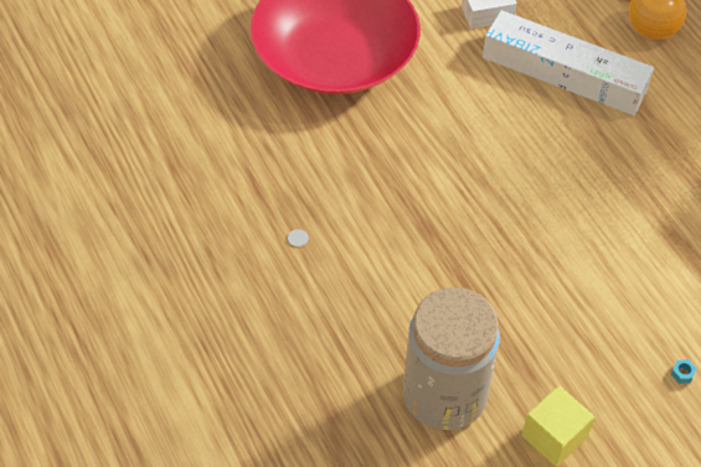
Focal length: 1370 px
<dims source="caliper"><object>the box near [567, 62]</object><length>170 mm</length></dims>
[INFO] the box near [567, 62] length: 170 mm
